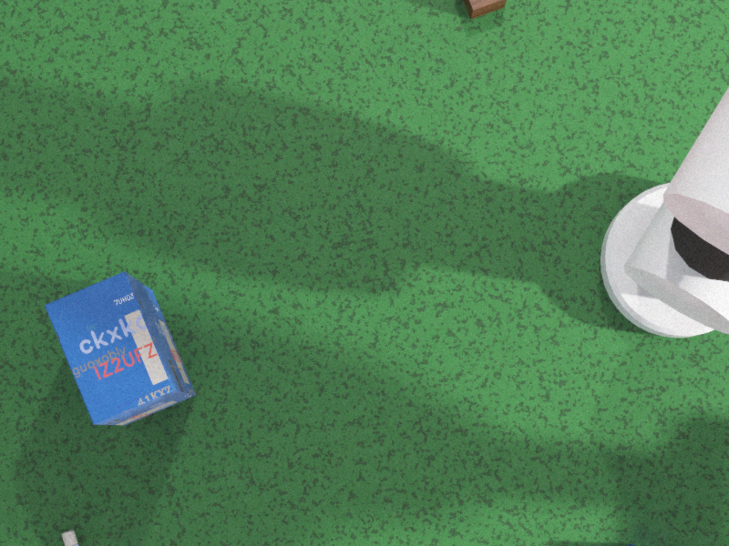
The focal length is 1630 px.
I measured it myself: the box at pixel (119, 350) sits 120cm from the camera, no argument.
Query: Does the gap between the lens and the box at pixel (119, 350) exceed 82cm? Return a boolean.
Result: true
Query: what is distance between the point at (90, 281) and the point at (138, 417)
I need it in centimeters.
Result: 13
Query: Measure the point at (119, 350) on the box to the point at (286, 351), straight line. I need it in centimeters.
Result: 20
